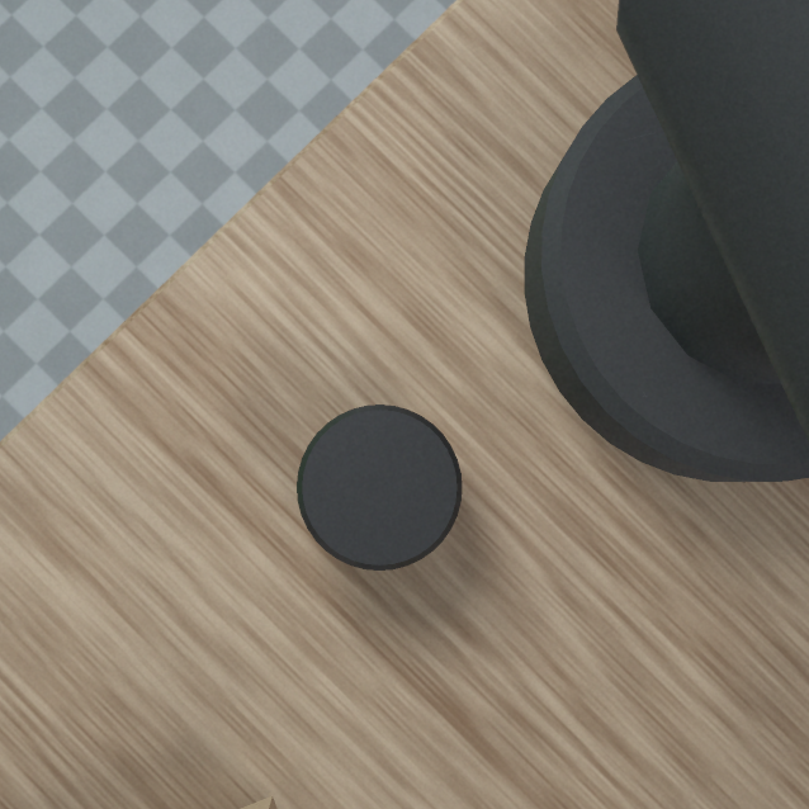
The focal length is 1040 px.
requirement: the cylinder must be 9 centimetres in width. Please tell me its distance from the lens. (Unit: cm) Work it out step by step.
Real size ≈ 4.0 cm
Edge pixels: (297, 487), (462, 487)
Apparent size = 462 - 297 = 165 px
Depth = focal length · real size / apparent size = 1040 · 4.0 / 165 = 25.2 cm
